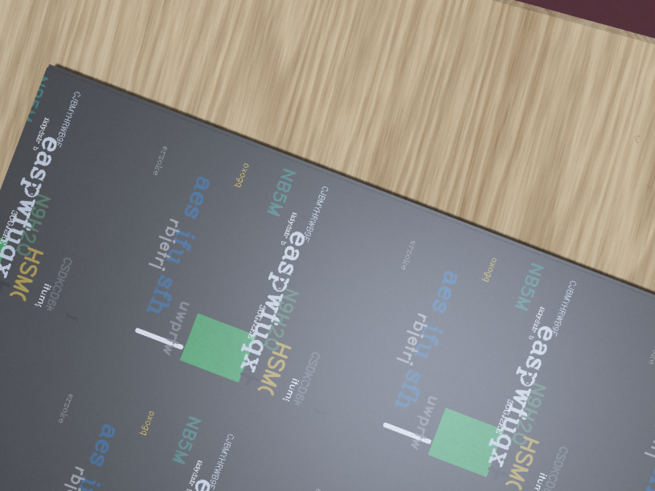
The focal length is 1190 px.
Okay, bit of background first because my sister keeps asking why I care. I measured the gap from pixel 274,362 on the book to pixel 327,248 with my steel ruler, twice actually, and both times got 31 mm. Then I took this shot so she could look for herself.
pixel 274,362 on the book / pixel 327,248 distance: 31 mm
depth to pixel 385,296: 295 mm
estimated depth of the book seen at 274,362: 296 mm
